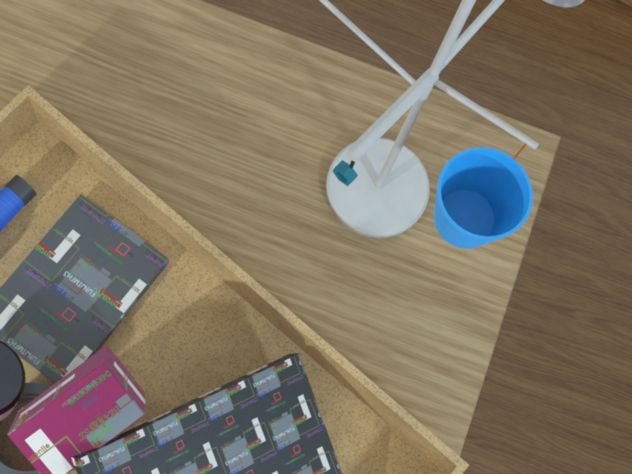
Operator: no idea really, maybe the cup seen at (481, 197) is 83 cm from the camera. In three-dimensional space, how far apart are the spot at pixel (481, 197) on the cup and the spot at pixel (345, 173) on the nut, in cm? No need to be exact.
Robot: 14 cm
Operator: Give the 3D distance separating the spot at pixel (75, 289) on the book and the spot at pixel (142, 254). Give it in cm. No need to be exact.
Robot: 8 cm
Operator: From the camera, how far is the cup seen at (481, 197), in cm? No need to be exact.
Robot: 99 cm
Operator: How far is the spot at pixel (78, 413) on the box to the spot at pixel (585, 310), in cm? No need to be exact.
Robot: 138 cm
